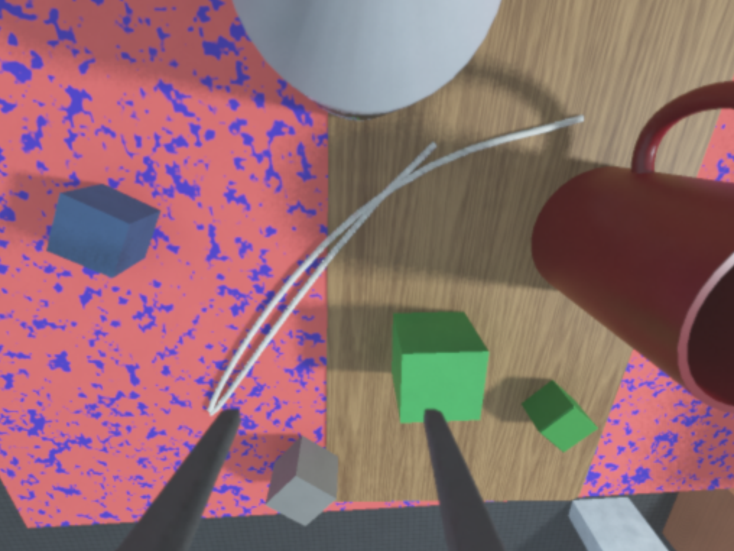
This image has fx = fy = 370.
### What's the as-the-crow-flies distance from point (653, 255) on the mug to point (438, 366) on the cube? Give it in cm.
Roughly 10.8 cm.

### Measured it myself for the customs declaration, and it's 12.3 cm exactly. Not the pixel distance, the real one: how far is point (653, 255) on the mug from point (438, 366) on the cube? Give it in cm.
12.3 cm.

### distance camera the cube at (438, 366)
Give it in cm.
Roughly 22.6 cm.

